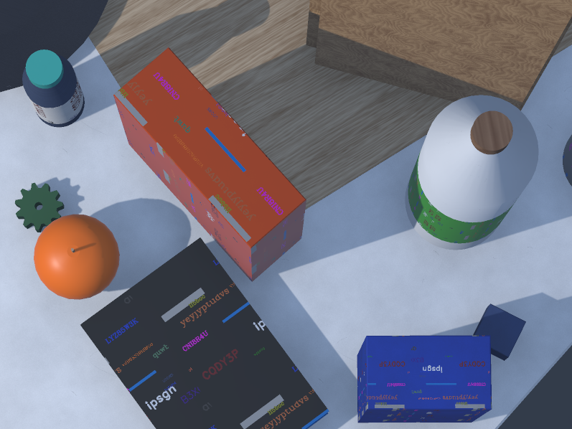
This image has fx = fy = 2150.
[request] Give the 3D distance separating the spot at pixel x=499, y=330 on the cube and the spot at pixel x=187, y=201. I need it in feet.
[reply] 0.9
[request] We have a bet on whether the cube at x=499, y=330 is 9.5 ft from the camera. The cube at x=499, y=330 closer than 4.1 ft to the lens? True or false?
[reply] false
